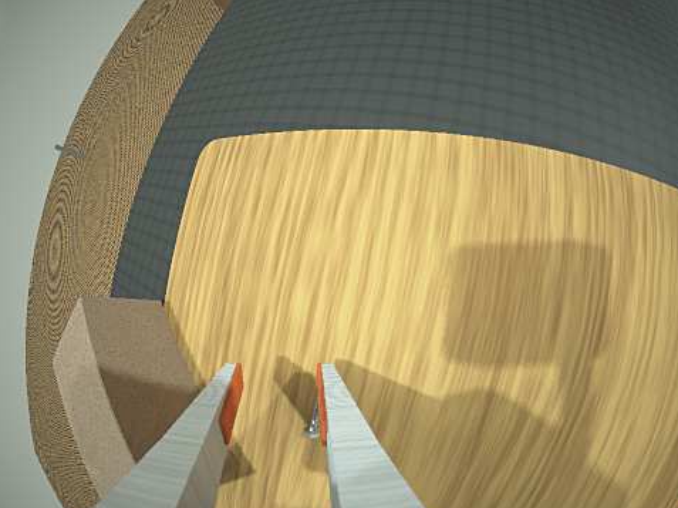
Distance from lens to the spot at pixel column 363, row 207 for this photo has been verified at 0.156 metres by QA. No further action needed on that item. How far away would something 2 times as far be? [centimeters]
It works out to 31.2 cm.
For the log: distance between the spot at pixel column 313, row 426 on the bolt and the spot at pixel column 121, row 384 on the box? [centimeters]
Straight line: 11.3 cm.
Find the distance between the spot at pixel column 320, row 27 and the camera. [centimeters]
19.3 cm from the camera.
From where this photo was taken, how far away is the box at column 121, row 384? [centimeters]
The depth is 12.7 cm.
